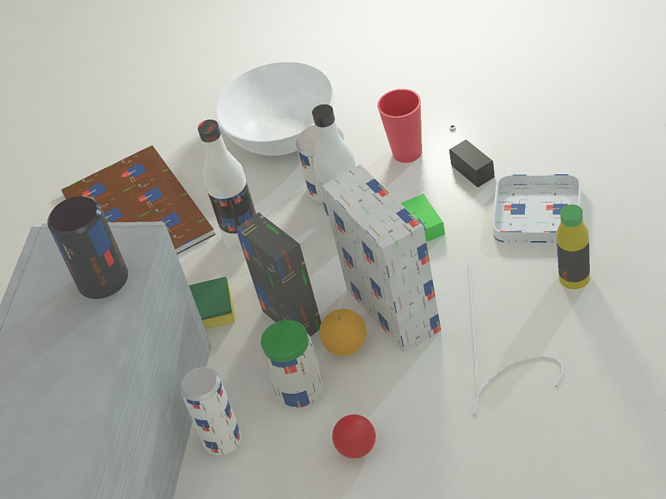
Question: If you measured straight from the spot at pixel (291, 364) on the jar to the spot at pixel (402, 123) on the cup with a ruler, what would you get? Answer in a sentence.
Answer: As the crow flies, the spot at pixel (291, 364) on the jar to the spot at pixel (402, 123) on the cup is 0.48 m.

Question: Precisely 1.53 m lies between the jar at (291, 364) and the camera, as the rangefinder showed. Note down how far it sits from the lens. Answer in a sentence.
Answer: The camera is separated from the jar at (291, 364) by 1.53 m.

